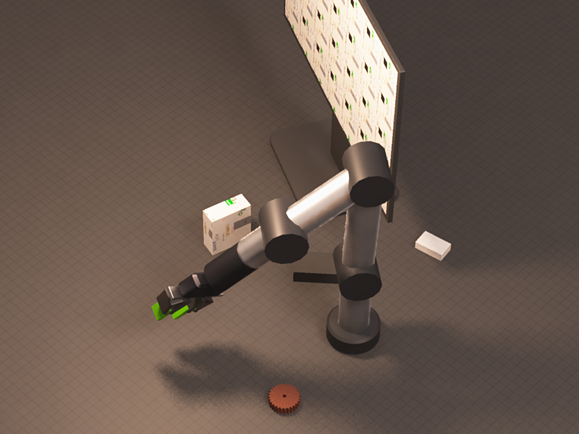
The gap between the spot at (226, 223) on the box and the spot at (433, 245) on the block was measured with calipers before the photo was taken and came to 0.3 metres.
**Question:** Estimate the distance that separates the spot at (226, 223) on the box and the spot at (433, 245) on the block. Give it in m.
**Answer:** 0.3 metres

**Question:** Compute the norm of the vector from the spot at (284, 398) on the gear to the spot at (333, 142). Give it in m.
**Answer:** about 0.46 metres

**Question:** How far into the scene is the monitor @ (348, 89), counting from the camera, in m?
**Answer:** about 2.41 metres

